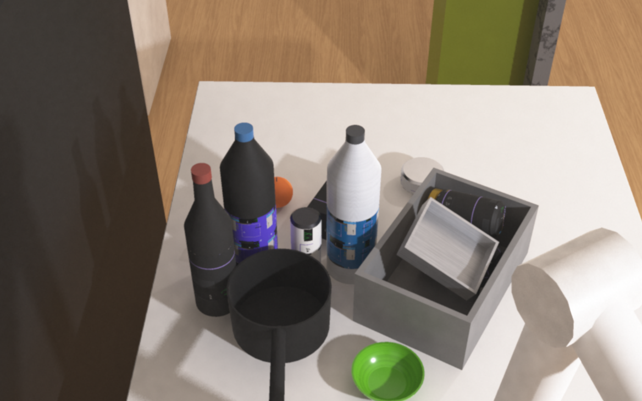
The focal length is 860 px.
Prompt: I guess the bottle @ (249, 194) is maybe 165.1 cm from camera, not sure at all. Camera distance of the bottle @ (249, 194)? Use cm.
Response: ~137.4 cm

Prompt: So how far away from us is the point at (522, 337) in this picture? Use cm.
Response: ~77.4 cm

